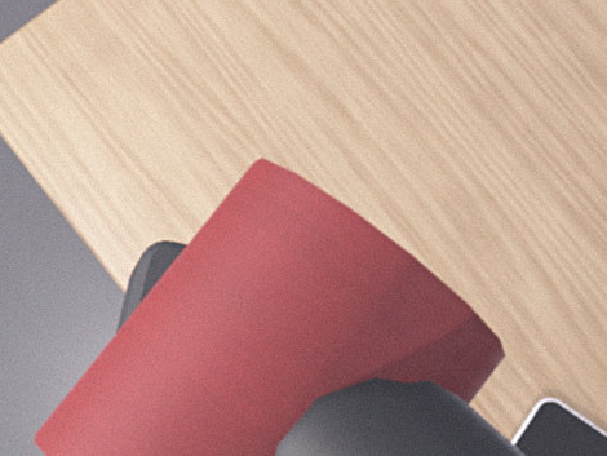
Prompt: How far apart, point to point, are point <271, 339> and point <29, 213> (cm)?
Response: 132

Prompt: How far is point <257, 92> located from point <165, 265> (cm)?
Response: 51

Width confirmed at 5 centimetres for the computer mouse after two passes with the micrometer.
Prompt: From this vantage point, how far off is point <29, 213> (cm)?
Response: 160

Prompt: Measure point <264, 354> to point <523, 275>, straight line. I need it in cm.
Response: 64

